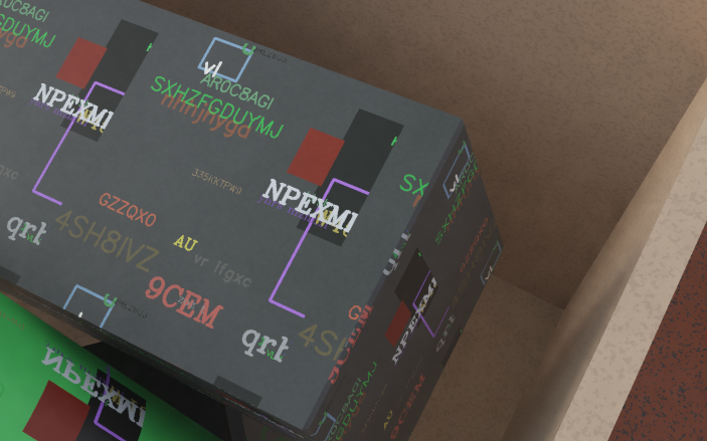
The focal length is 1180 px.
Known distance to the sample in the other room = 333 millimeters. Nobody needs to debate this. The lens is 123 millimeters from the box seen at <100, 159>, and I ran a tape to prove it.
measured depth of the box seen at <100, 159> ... 123 millimeters
